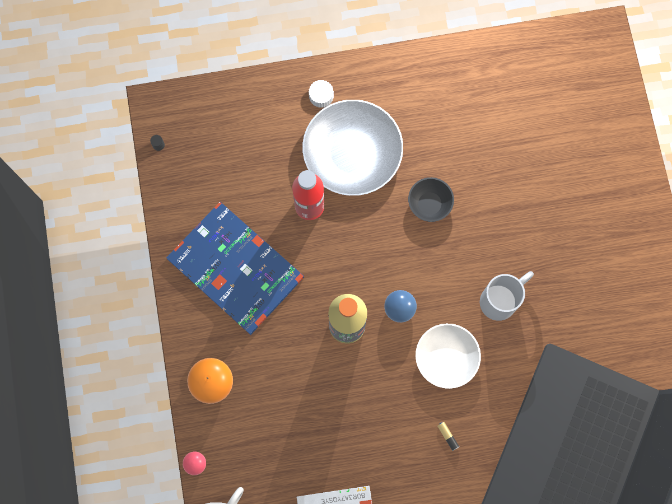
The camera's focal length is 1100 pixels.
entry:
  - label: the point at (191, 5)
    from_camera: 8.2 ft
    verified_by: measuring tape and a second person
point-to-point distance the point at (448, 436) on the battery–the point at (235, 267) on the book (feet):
1.4
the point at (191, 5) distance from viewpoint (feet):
8.2
